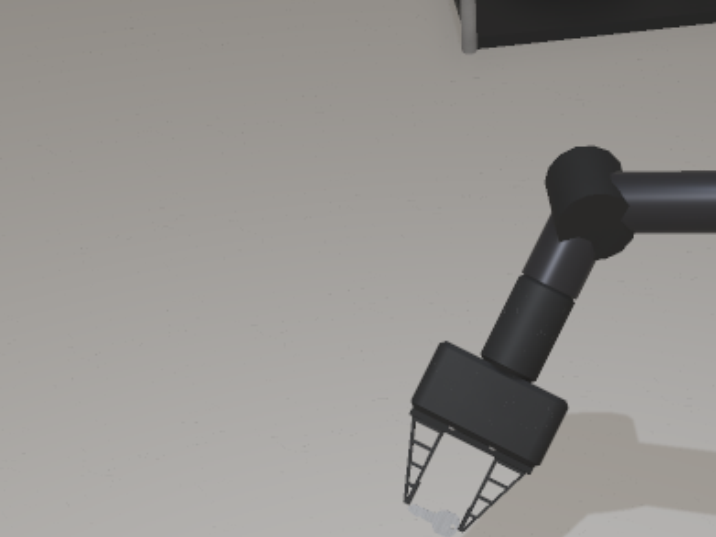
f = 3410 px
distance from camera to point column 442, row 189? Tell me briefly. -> Close to 10.3 feet.
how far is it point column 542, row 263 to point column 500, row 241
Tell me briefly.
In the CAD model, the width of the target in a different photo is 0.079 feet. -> Close to 1.7 feet.
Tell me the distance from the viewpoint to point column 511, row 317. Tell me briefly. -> I'd say 8.4 feet.
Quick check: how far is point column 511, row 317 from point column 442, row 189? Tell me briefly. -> Looks like 2 feet.
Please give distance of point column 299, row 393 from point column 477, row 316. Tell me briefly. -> Straight line: 0.6 feet.
